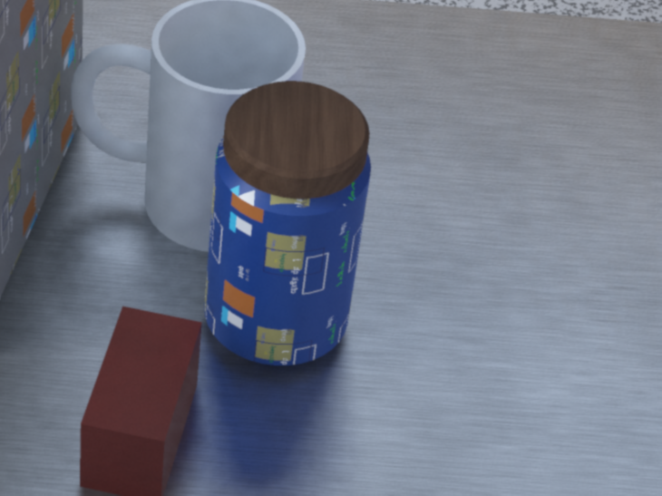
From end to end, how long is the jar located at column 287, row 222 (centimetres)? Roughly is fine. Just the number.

12

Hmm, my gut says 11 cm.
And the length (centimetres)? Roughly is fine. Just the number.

12

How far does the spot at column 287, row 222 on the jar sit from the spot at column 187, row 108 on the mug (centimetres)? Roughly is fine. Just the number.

9

